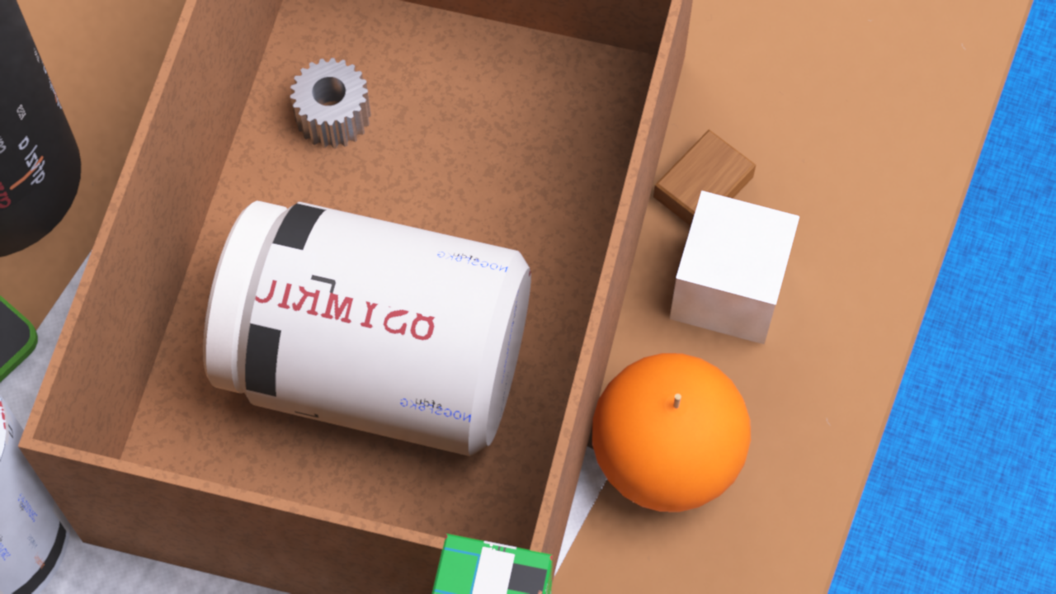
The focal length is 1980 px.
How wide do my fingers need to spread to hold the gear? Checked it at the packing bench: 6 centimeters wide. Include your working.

True size = 6.0 cm (as stated)
Answer: 6.0 cm
